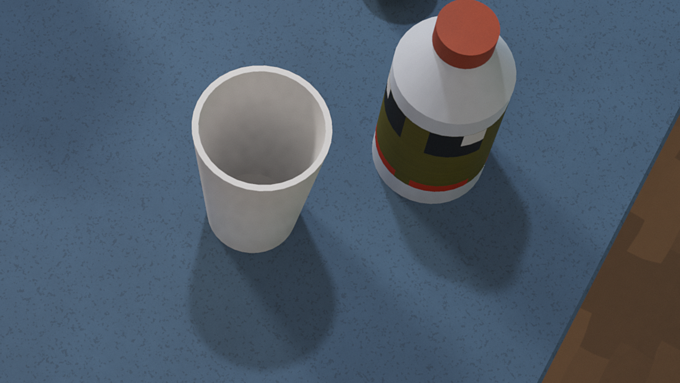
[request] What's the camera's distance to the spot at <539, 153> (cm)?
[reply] 94 cm from the camera.
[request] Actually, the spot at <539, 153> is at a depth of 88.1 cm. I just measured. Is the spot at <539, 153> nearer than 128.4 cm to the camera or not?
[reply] yep
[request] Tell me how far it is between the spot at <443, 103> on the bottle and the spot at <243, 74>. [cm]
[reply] Straight line: 9 cm.
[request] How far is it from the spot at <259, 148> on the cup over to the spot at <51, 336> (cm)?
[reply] I get 13.1 cm.
